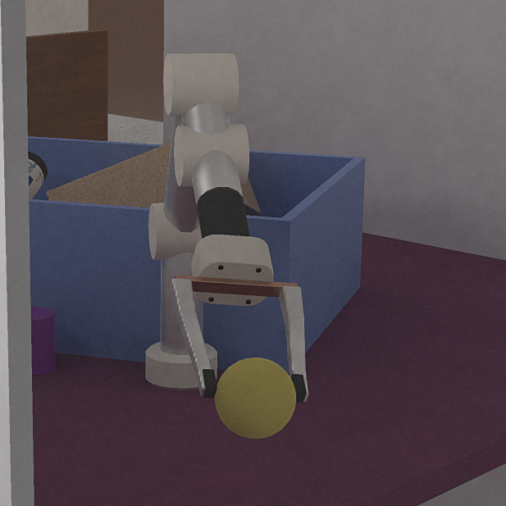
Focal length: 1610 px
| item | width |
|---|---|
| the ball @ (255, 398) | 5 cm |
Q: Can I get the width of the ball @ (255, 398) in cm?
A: The answer is 5 cm.
